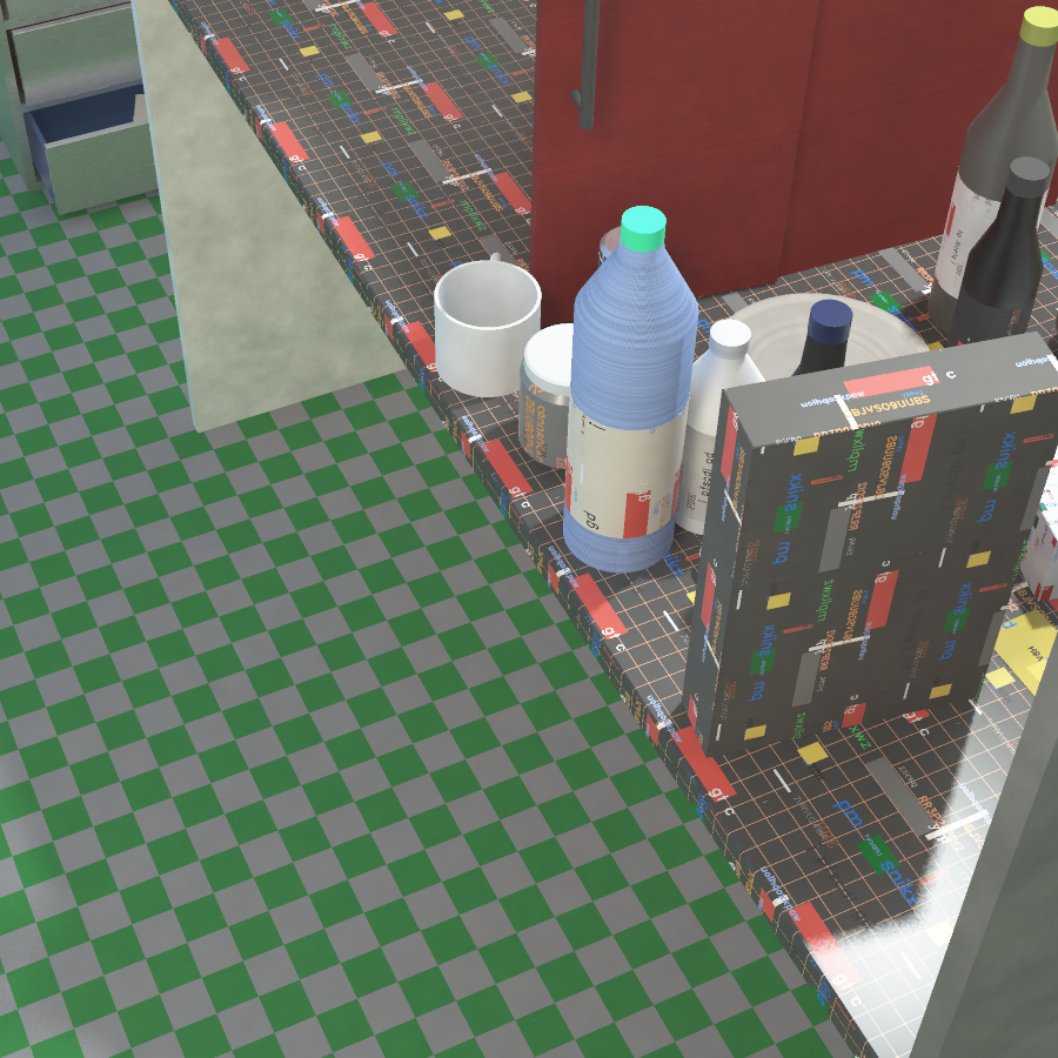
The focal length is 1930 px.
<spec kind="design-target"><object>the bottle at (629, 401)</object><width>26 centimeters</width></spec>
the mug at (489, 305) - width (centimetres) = 9
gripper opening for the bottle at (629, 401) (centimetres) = 9
